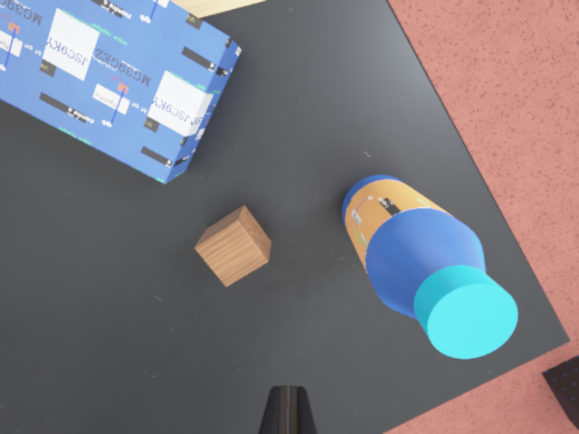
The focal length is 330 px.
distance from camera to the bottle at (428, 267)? About 0.124 m
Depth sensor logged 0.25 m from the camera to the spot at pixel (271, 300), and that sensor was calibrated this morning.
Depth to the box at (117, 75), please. About 0.162 m
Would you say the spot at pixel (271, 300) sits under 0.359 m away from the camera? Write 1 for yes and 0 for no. 1
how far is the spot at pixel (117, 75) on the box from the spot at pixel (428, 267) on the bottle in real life About 0.168 m
